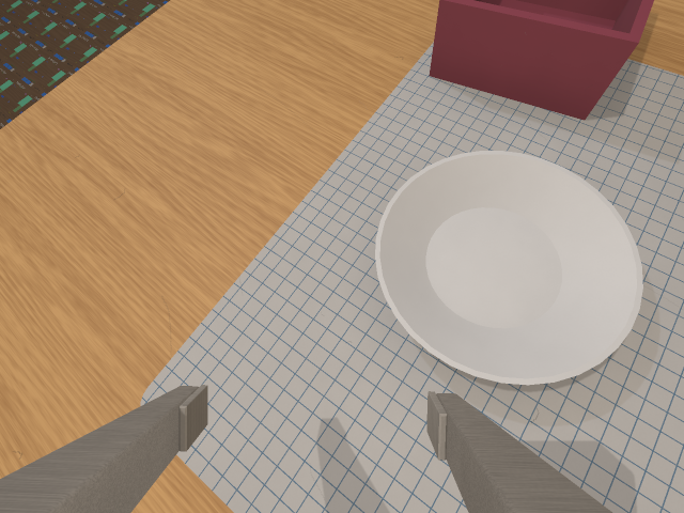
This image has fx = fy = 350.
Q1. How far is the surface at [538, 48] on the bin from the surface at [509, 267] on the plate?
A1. Close to 15.1 cm.

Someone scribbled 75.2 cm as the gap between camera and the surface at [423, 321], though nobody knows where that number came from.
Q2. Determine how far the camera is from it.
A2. Roughly 20.3 cm from the viewpoint.

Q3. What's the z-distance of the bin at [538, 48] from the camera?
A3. The depth is 23.9 cm.

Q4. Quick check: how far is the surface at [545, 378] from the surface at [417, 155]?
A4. The distance is about 17.2 cm.

